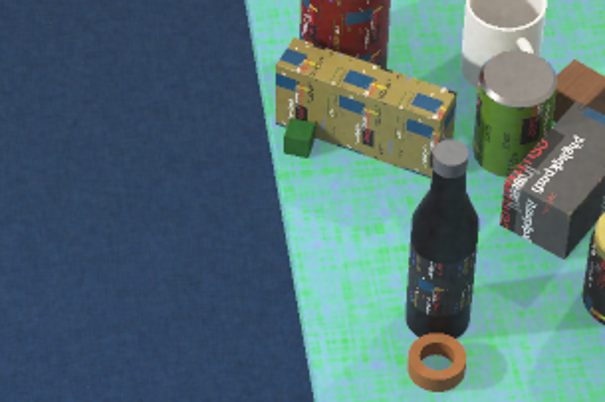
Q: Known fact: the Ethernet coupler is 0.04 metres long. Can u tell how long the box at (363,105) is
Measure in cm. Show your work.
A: Distance from the camera ≈ 262.2 cm
Opposite edges: (276, 78), (450, 137)
Apparent size = √((450 − 276)² + (137 − 78)²) = 184 px
Focal length ≈ 2730 px
Real size = distance from the camera × apparent size / focal length = 262.2 × 184 / 2730 = 17.7 cm
